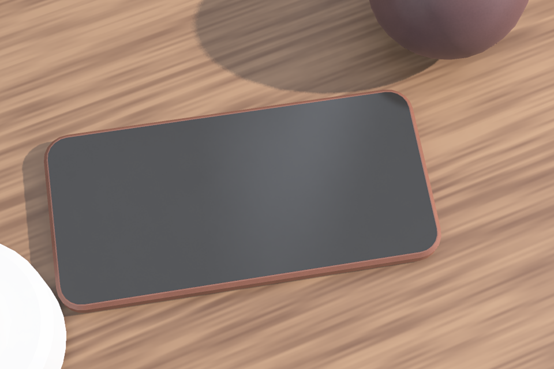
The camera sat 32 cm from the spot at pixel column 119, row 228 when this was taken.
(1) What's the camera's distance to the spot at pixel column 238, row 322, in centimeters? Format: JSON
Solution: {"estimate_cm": 31.7}
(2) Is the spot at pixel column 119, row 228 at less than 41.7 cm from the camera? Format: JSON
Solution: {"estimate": true}
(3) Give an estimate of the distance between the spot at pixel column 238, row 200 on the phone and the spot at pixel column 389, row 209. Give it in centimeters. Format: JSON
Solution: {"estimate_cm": 4.8}
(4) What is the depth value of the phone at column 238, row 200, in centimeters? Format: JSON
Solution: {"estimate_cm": 32.4}
